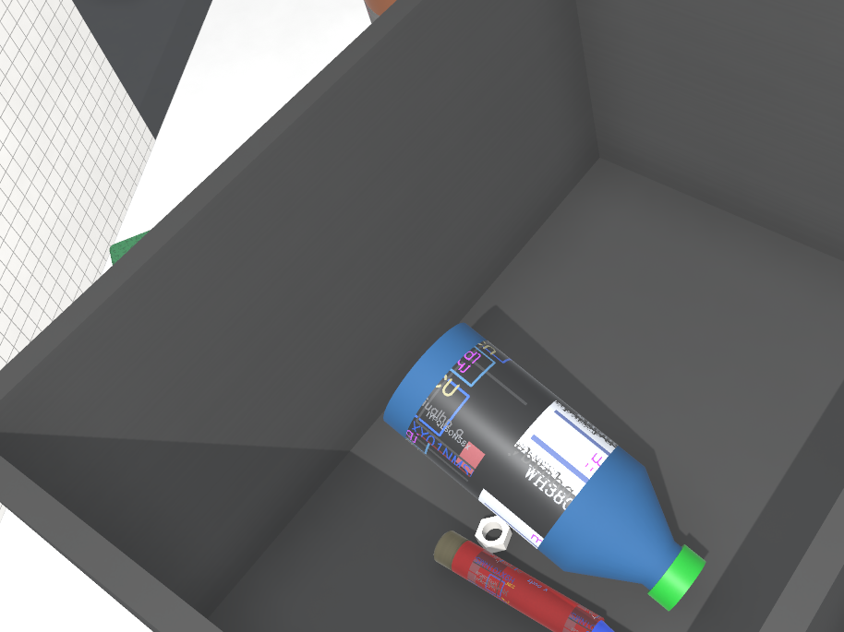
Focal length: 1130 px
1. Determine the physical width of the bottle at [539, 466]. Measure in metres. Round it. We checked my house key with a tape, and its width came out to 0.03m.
0.06m
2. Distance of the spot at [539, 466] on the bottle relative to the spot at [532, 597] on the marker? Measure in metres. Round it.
0.07m
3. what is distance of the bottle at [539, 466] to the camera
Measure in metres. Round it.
0.54m
